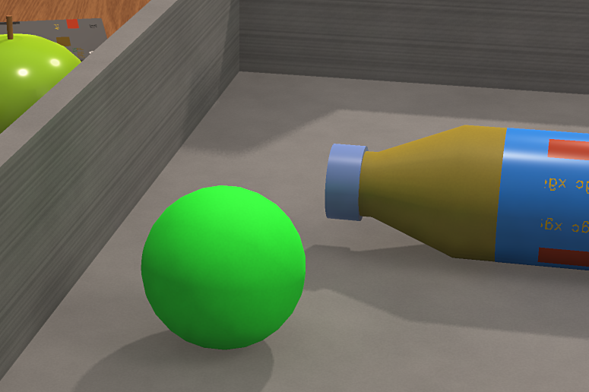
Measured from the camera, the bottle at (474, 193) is 55.2 cm away.
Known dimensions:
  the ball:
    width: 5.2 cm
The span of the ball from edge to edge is 5.2 cm.
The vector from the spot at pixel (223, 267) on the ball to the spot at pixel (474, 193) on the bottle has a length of 11.3 cm.
